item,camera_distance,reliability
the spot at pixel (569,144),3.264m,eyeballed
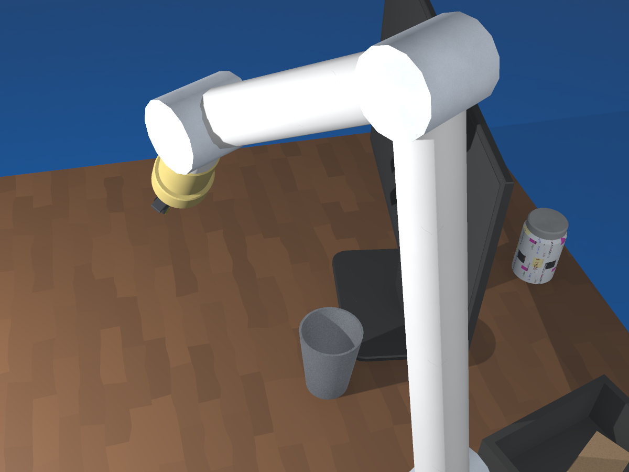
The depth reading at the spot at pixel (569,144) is 3.042m.
